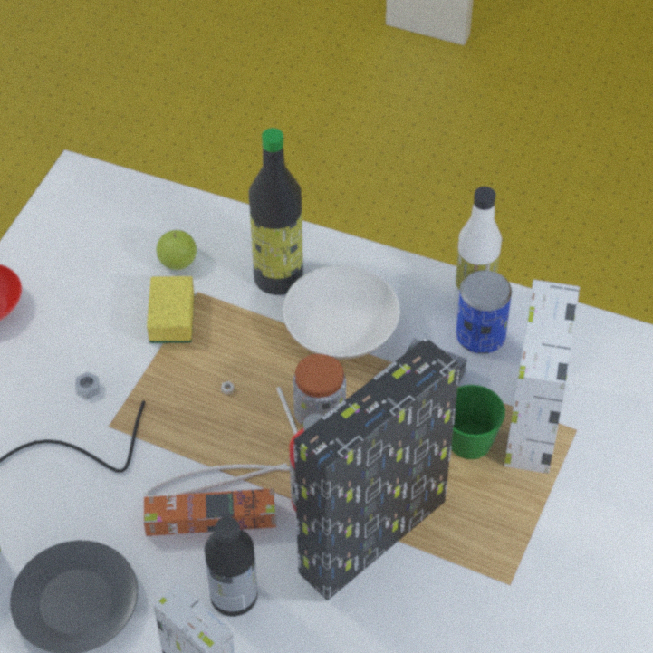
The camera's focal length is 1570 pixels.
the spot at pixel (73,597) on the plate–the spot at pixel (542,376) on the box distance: 0.67 metres
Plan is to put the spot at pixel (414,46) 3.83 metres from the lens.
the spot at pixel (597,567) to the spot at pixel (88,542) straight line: 0.67 metres
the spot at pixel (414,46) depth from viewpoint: 3.6 metres
